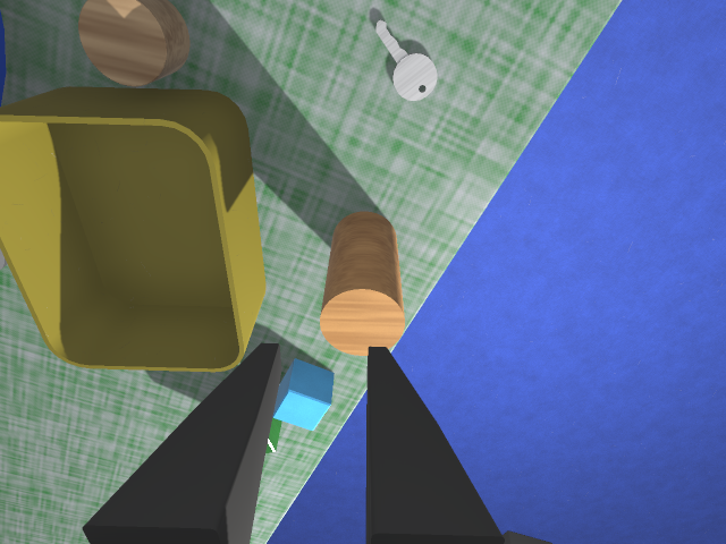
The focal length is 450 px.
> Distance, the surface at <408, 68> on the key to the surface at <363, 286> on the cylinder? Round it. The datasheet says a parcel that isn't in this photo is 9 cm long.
About 12 cm apart.
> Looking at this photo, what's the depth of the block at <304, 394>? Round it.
Looks like 34 cm.
